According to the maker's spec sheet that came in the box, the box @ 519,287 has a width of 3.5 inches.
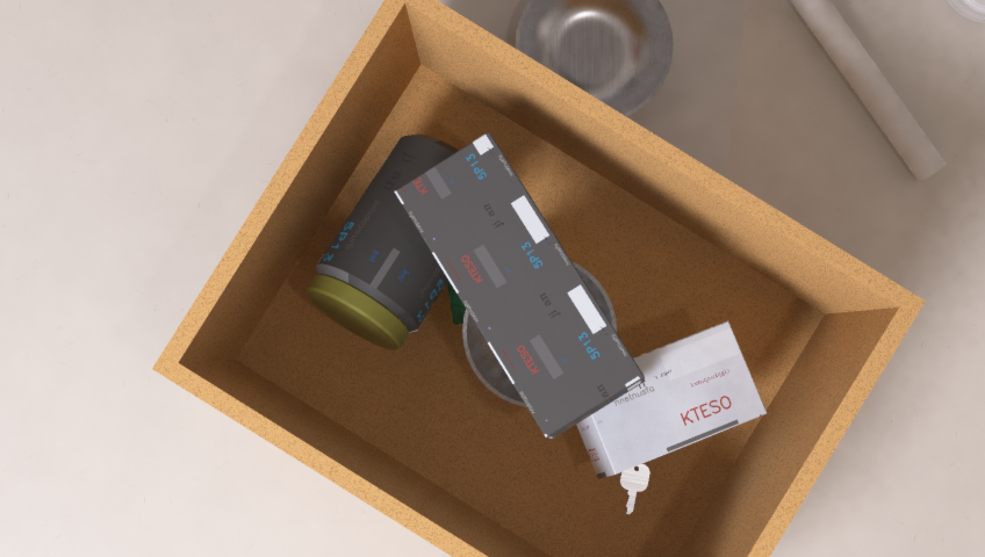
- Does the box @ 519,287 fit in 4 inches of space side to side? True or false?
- true
